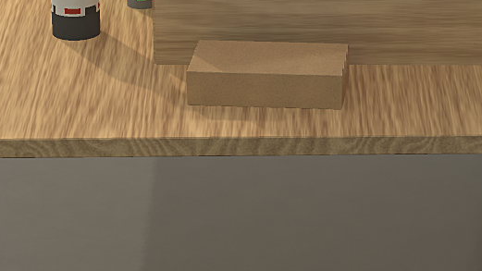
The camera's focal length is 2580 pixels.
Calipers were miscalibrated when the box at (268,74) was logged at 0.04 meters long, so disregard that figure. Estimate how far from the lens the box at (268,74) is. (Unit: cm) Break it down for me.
Real span: about 23.4 cm
Opposite edges: (187, 72), (348, 76)
Apparent span = sqrt((348 - 187)^2 + (76 - 72)^2) = 161 px
Depth = focal length * real span / apparent span = 2580 * 23.4 / 161 = 375.0 cm
